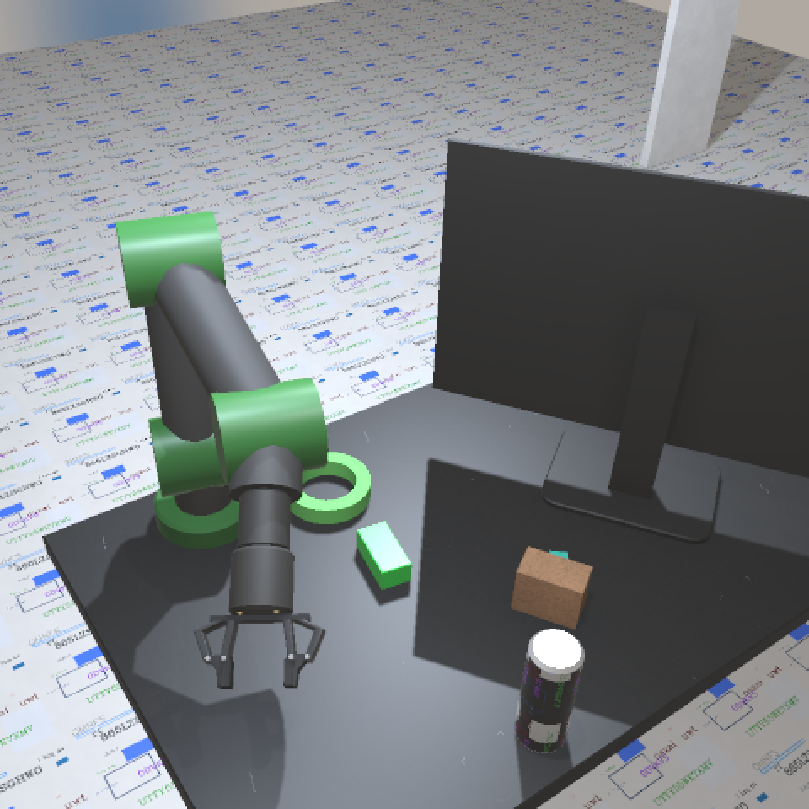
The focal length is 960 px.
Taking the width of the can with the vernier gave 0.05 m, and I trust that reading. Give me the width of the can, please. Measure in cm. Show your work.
True size ~ 5.0 cm, as given
No estimate is needed, so the answer is 5.0 cm.
